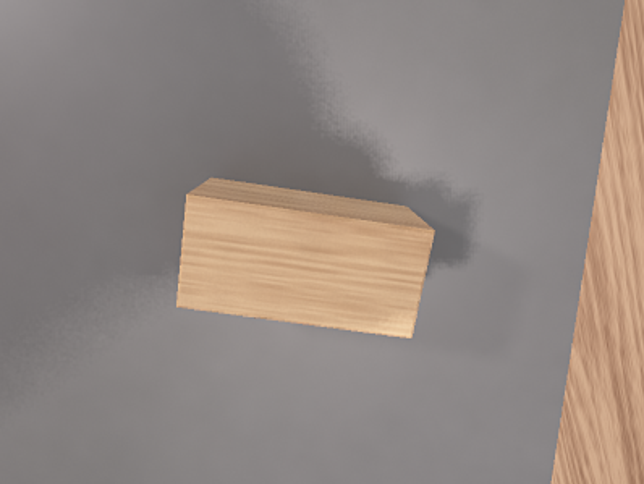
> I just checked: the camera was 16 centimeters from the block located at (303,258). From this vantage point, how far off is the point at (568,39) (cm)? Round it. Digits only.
19
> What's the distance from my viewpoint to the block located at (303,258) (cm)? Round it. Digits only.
16
